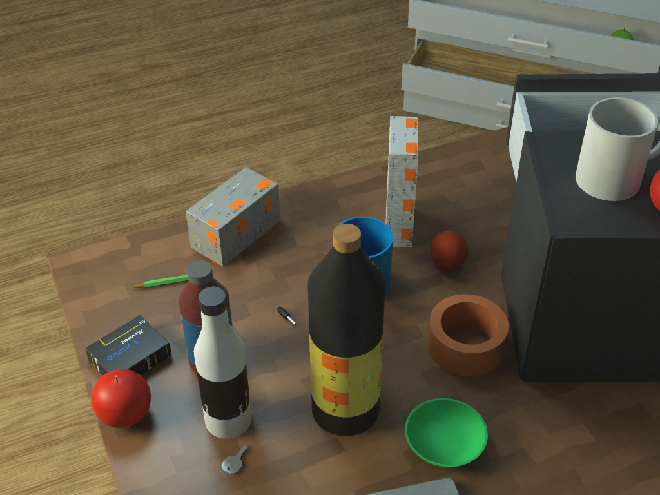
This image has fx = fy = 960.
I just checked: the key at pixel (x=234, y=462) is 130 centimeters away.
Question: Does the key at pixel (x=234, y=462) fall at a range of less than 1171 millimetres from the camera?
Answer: no

